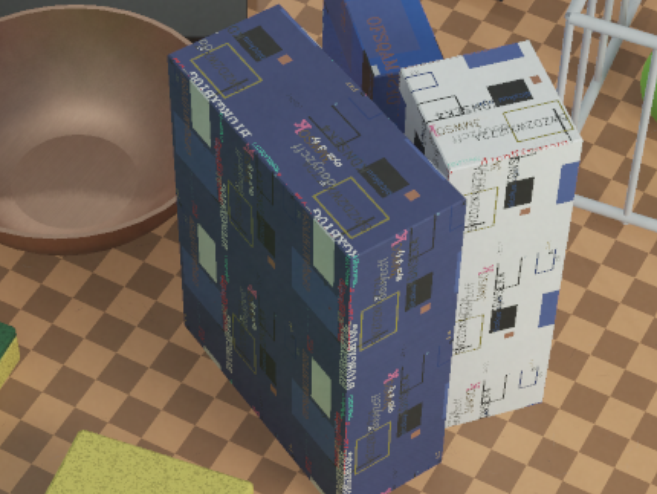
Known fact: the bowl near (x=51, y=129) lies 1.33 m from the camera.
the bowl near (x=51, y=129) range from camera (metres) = 1.33
